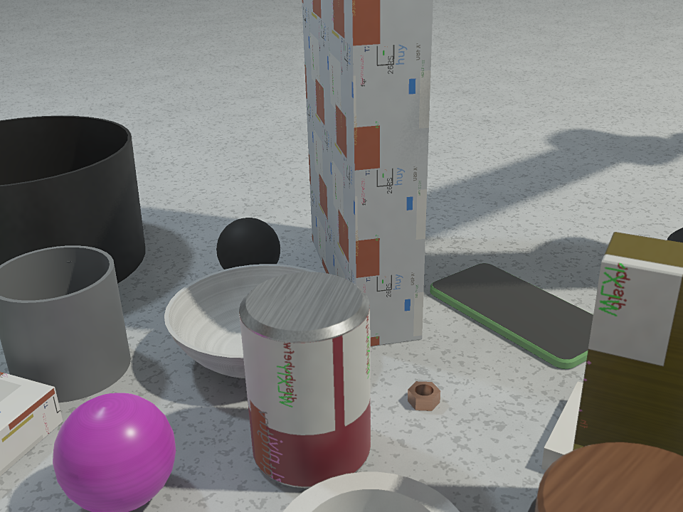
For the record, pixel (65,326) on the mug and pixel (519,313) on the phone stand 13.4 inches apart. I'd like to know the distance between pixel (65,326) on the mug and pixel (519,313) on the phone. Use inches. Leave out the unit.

13.4

